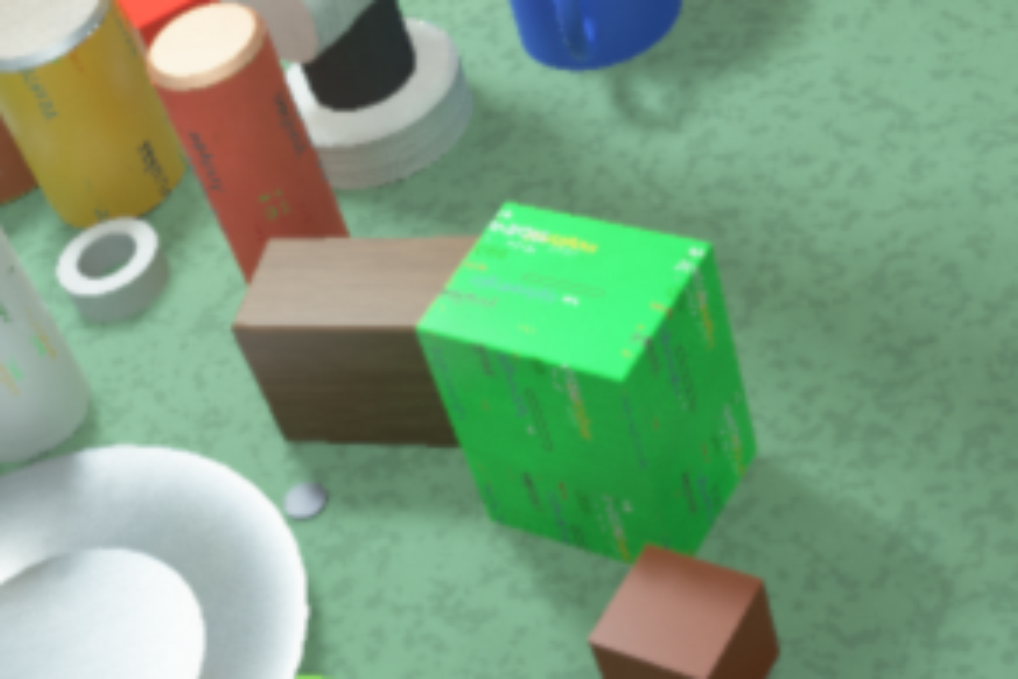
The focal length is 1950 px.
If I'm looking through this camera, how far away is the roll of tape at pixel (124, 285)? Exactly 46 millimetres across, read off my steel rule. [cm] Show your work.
Physical span = 4.6 cm (given)
Edge pixels: (70, 292), (158, 248)
Span in the image = sqrt((158 - 70)^2 + (292 - 248)^2) = 98 px
Depth = focal length * physical span / span in the image = 1950 * 4.6 / 98 = 91.5 cm
